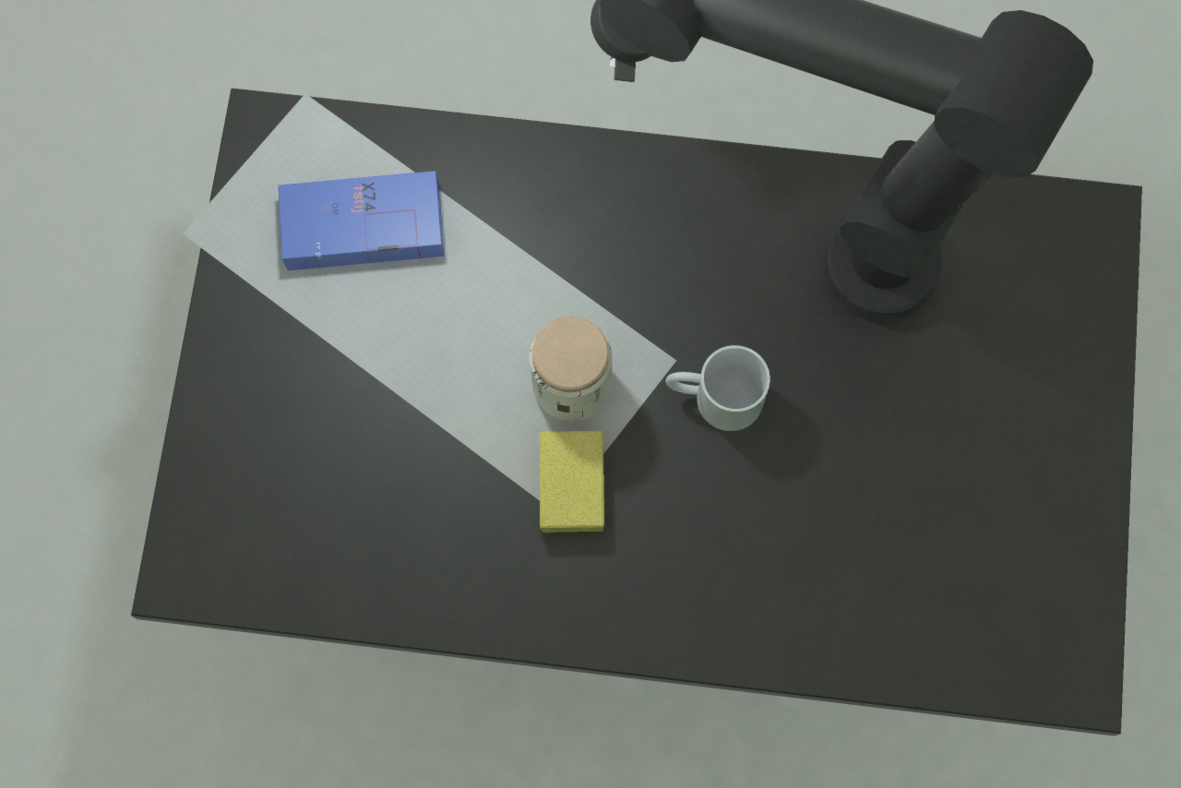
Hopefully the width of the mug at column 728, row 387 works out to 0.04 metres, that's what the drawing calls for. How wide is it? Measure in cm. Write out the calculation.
Depth ≈ 195.2 cm
Endpoints: (698, 405), (768, 369)
Size in the image = √((768 - 698)² + (405 - 369)²) = 79 px
Focal length ≈ 1800 px
Real size = depth · size in the image / focal length = 195.2 · 79 / 1800 = 8.6 cm
